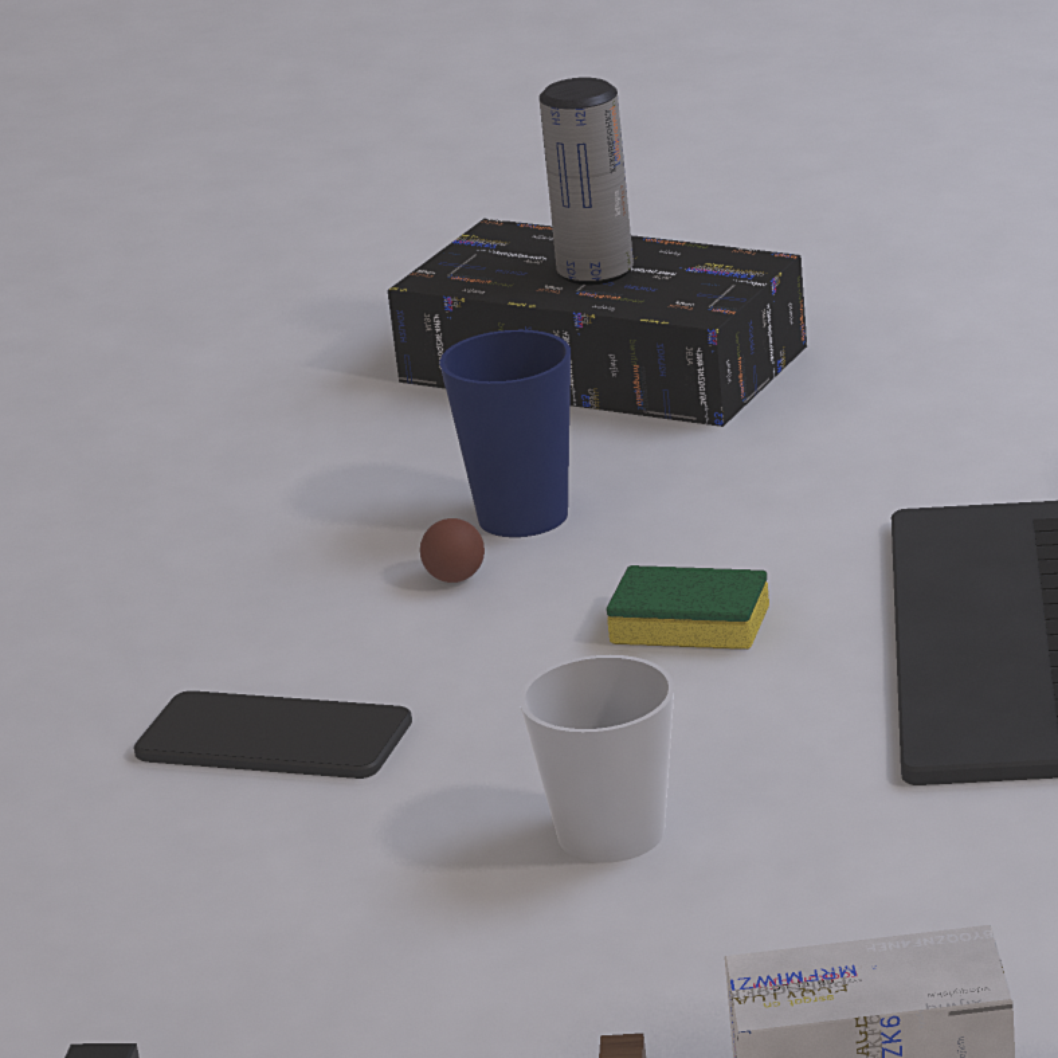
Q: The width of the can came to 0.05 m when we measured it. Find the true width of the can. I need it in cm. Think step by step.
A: True size ≈ 5.0 cm (your figure)
So the width is 5.0 cm.
